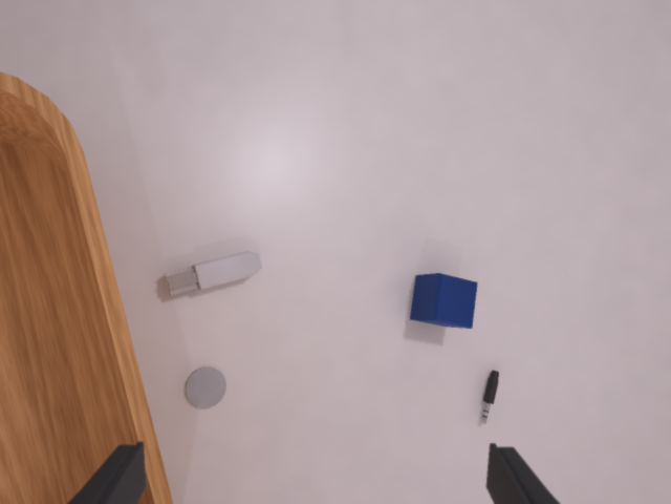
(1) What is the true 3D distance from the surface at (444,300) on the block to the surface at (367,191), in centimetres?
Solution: 8.3 centimetres
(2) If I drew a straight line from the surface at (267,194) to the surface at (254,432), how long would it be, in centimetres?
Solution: 13.4 centimetres
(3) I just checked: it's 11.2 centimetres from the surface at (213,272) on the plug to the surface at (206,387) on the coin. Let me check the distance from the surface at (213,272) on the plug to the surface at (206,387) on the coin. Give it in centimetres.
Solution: 11.2 centimetres
